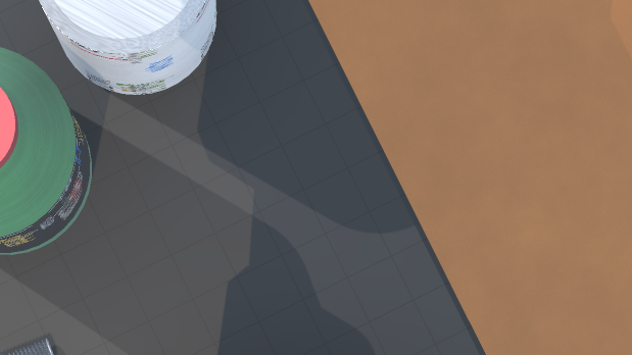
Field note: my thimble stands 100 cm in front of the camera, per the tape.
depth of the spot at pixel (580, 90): 178.6 cm
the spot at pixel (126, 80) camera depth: 101.3 cm
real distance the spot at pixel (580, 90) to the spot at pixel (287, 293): 74.5 cm
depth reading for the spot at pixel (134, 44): 93.4 cm
